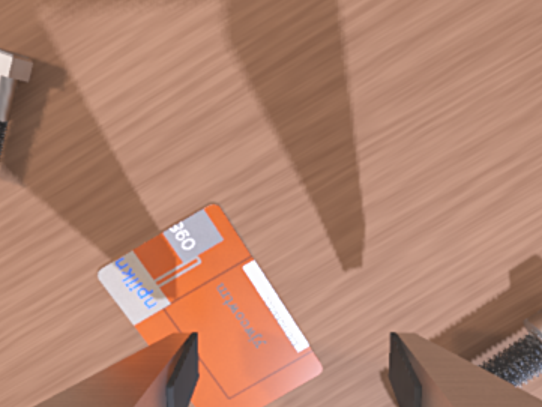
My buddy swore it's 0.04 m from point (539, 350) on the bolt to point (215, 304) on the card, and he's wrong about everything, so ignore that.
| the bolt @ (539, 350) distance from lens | 0.18 m |
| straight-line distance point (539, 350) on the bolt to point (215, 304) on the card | 0.13 m |
